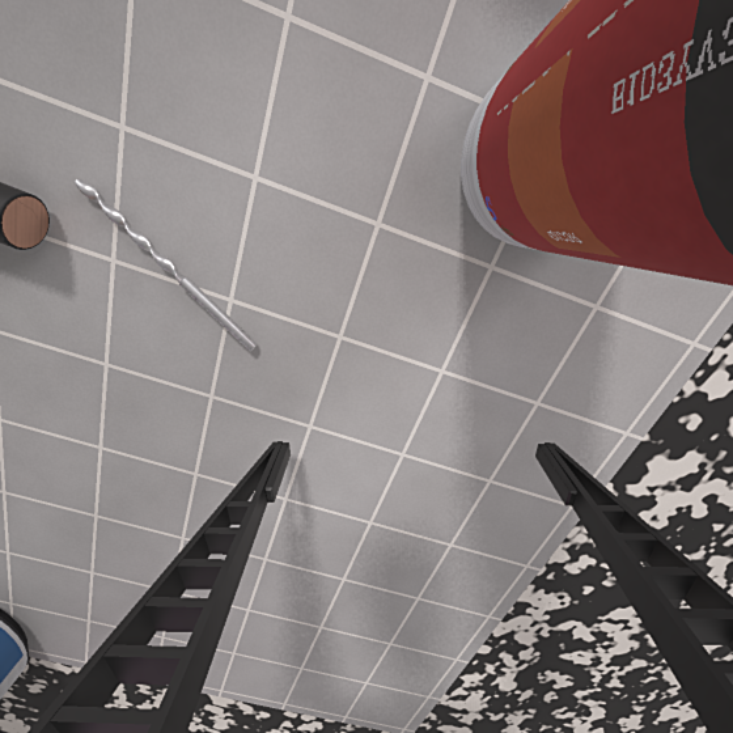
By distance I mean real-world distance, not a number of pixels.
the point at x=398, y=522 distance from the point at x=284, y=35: 14.8 cm
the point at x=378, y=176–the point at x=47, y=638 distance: 24.6 cm
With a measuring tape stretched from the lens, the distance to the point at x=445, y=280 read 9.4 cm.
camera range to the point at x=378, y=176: 8.5 cm
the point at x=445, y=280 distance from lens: 9.4 cm
